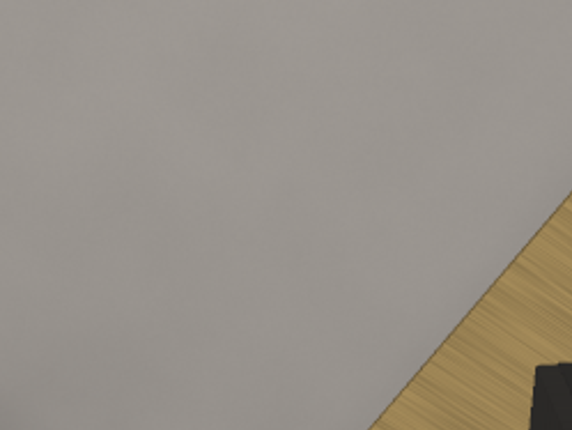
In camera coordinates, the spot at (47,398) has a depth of 24 cm.
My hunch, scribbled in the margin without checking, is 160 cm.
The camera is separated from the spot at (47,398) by 24 cm.
